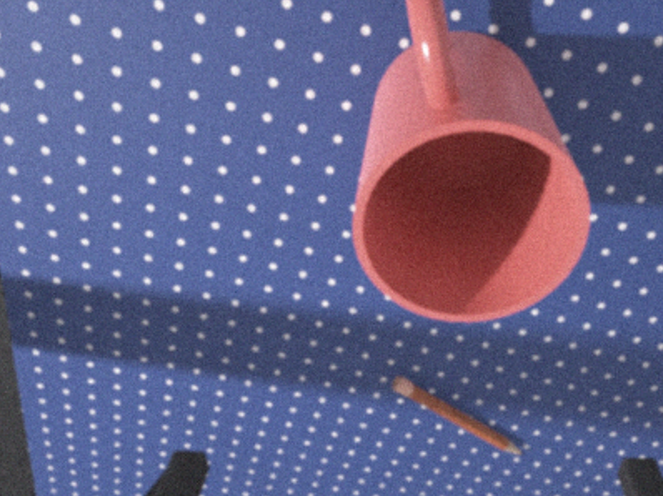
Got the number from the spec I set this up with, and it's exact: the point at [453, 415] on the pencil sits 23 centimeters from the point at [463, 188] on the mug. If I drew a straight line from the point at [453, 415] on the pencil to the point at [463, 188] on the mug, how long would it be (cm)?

The straight-line distance between the point at [453, 415] on the pencil and the point at [463, 188] on the mug is 23 centimeters.

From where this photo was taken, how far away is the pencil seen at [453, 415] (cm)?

The camera is separated from the pencil seen at [453, 415] by 49 centimeters.

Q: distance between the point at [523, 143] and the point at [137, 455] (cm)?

The 3D distance between the point at [523, 143] and the point at [137, 455] comes to 50 centimeters.

